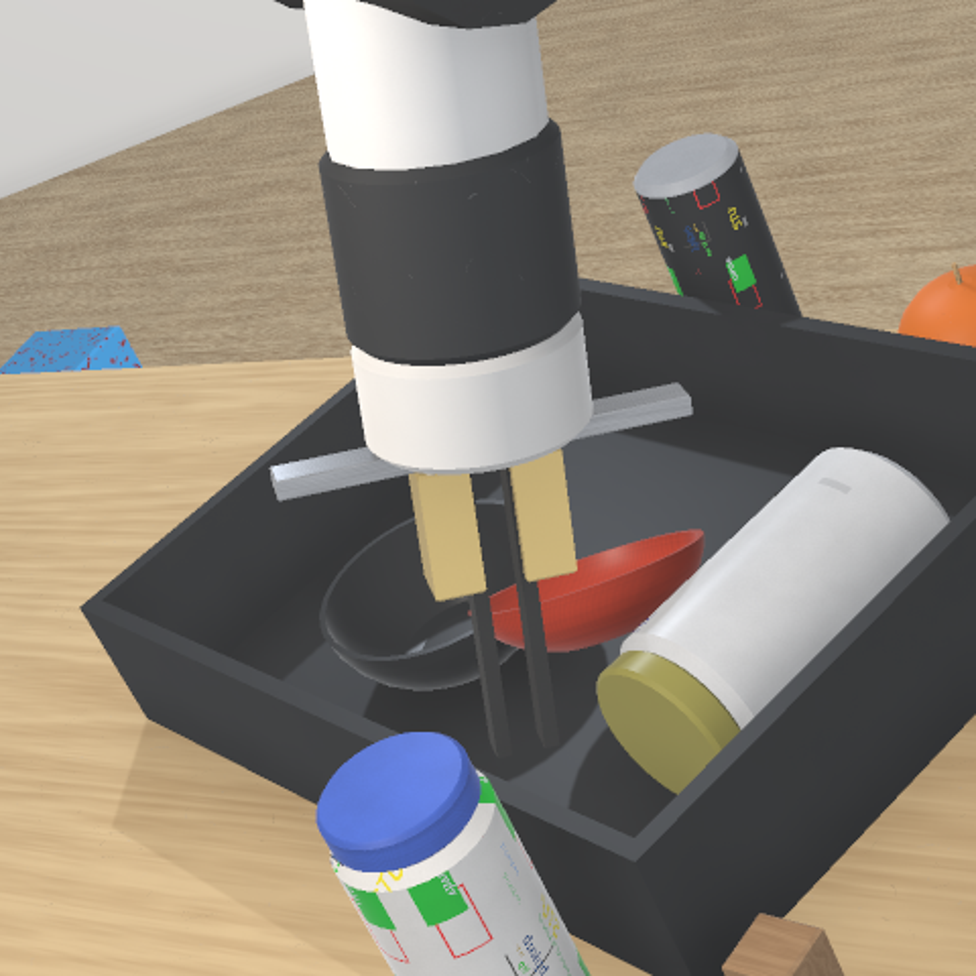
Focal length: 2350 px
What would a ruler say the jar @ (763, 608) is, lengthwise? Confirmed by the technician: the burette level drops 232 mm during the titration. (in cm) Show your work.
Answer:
Distance ≈ 96.4 cm
Edge pixels: (624, 745), (900, 466)
Apparent size = √((900 - 624)² + (745 - 466)²) = 392 px
Actual size = distance · apparent size / focal length = 96.4 · 392 / 2350 = 16.1 cm
